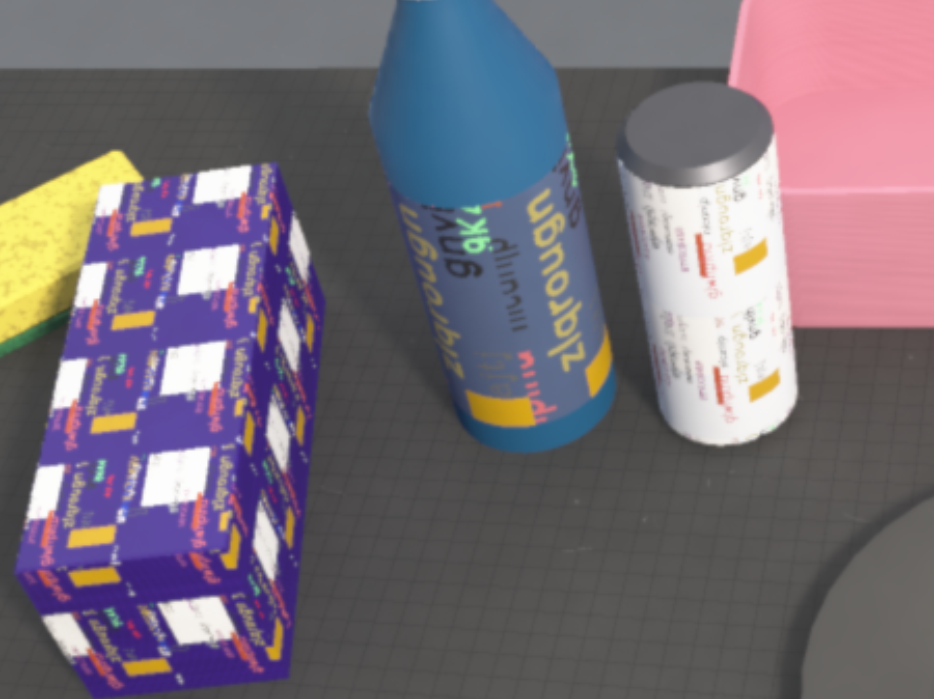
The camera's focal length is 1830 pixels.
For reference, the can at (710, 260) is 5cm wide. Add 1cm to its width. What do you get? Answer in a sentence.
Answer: It works out to 6cm.
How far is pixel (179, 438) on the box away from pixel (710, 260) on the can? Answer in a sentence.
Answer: Measured in 3D, the distance from pixel (179, 438) on the box to pixel (710, 260) on the can is 19cm.
